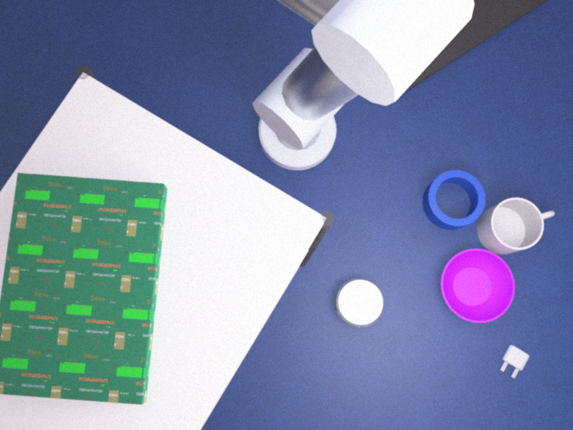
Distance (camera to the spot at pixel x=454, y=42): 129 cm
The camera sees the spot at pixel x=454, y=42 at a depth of 129 cm.
